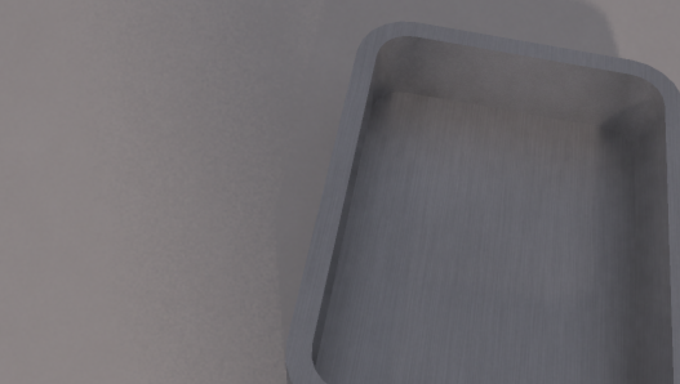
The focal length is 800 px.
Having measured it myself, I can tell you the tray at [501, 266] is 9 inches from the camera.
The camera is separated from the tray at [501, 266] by 9 inches.
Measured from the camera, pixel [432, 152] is 10 inches away.
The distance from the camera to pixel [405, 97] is 10 inches.
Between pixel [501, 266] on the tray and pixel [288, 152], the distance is 3 inches.
